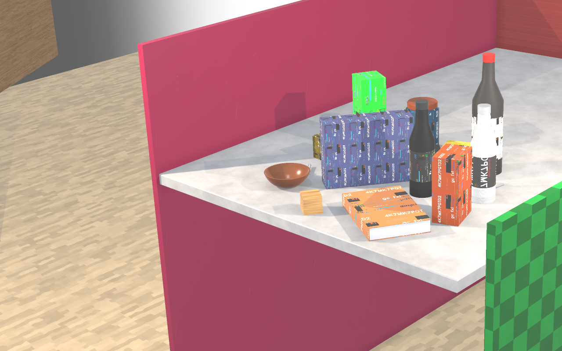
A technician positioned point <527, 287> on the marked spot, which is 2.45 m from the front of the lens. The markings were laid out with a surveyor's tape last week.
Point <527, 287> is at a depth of 2.45 m.
